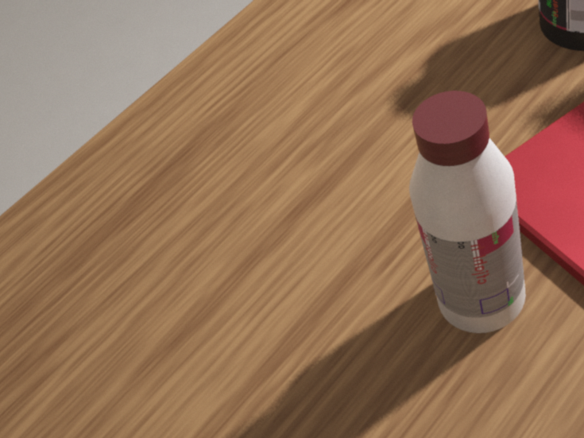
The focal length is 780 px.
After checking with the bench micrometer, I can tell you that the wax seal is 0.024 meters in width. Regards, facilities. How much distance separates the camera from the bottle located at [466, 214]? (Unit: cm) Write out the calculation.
Real size ≈ 4.4 cm
Endpoints: (415, 217), (516, 206)
Size in pixels = √((516 − 415)² + (217 − 206)²) = 102 px
Distance = focal length × real size ÷ size in pixels = 780 × 4.4 ÷ 102 = 33.6 cm
